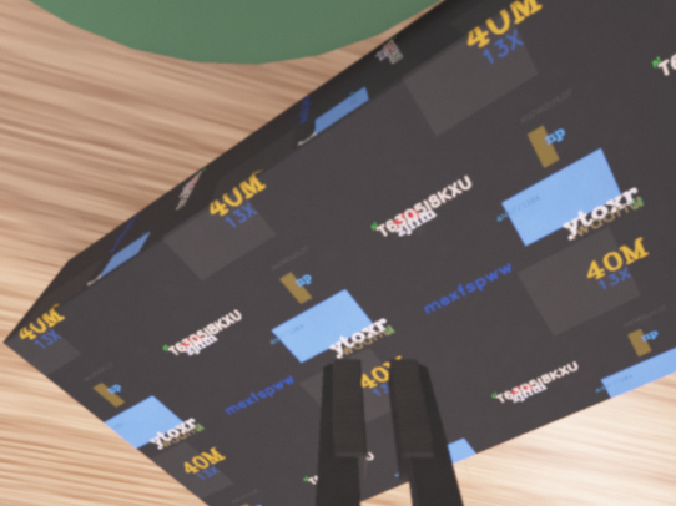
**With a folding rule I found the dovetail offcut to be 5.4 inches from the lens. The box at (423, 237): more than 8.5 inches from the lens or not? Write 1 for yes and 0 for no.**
0

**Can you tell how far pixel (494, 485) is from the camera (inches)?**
12.3 inches

